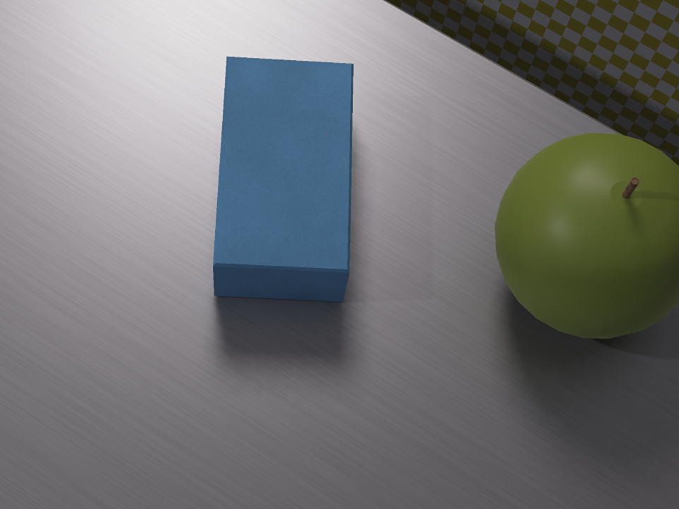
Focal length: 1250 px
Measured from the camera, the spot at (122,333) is 428 mm away.
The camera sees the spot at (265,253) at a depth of 412 mm.
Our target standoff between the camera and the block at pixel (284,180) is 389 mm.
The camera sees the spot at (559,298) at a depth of 399 mm.
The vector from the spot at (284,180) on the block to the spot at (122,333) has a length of 77 mm.
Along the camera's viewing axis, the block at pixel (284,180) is 423 mm out.
